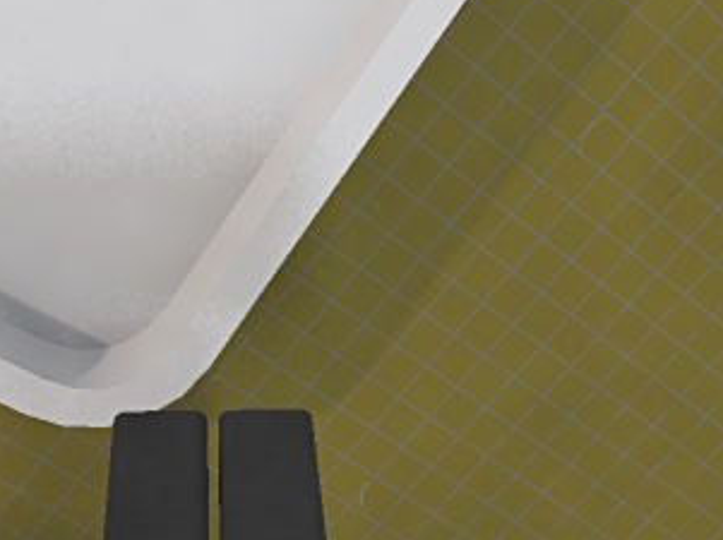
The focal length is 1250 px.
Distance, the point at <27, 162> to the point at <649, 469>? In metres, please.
0.153
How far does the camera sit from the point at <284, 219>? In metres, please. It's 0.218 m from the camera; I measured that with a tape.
0.218
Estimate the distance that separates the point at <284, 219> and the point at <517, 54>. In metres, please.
0.056
